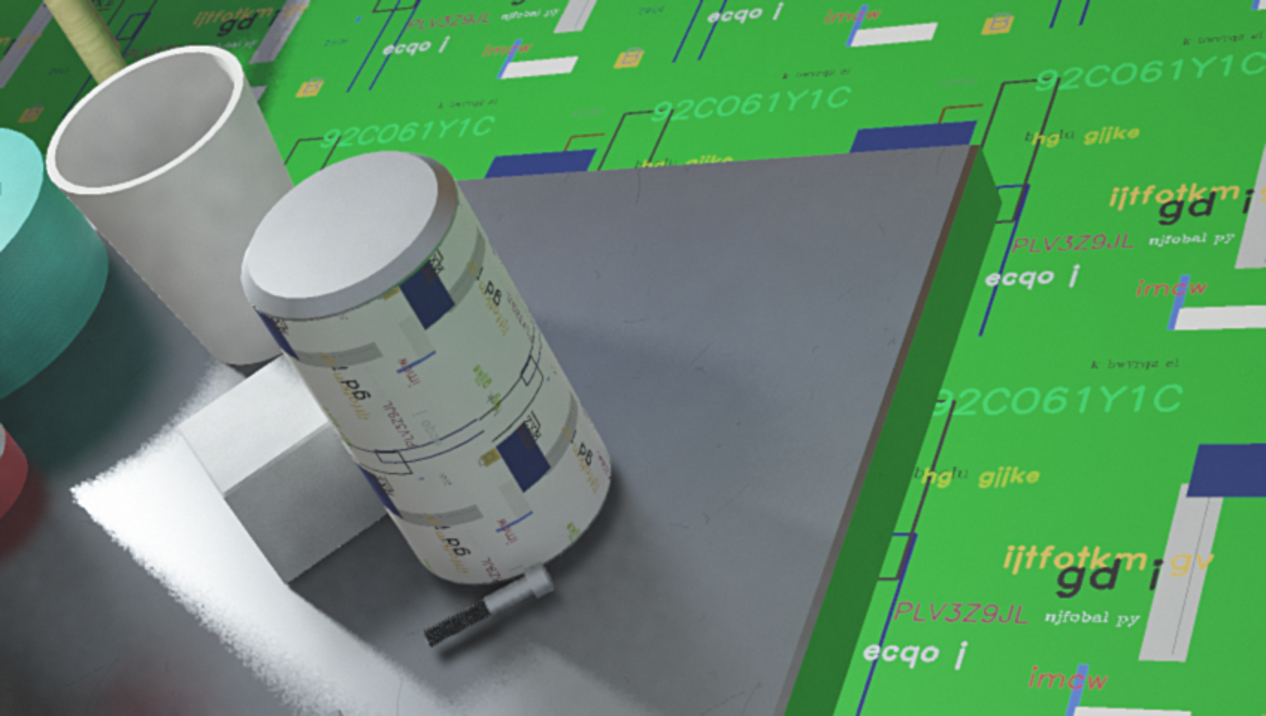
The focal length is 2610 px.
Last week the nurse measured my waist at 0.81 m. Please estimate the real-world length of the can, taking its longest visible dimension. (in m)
around 0.133 m
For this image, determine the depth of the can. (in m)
around 0.717 m
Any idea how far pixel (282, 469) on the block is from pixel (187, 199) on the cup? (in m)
around 0.107 m
